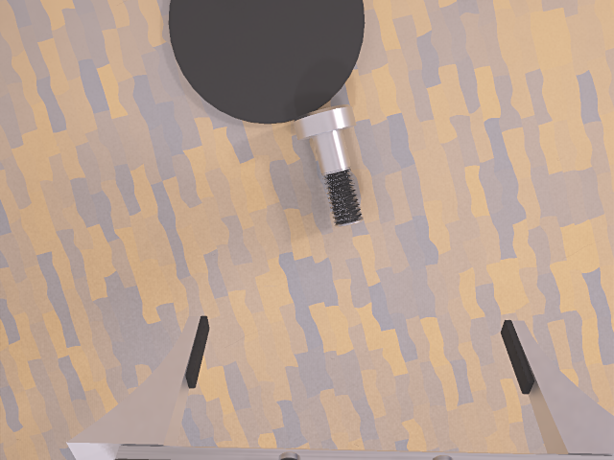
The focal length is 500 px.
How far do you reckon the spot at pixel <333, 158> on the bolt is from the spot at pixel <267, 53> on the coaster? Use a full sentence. The direct distance between the spot at pixel <333, 158> on the bolt and the spot at pixel <267, 53> on the coaster works out to 6.6 cm.
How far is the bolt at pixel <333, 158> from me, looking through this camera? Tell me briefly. The depth of the bolt at pixel <333, 158> is 24.8 cm.
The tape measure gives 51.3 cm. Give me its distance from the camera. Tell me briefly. The depth of the bolt at pixel <333, 158> is 51.3 cm.
